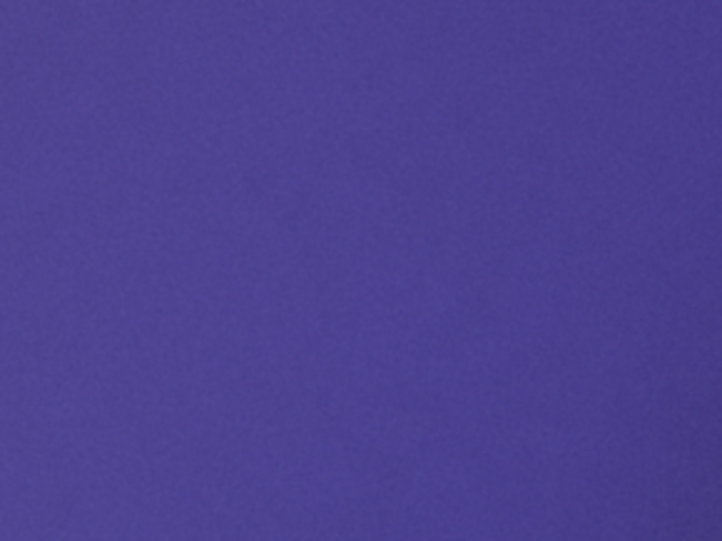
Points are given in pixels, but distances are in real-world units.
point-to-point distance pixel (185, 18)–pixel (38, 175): 1.6 centimetres
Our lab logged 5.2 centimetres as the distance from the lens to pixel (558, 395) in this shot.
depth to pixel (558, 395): 5.2 centimetres
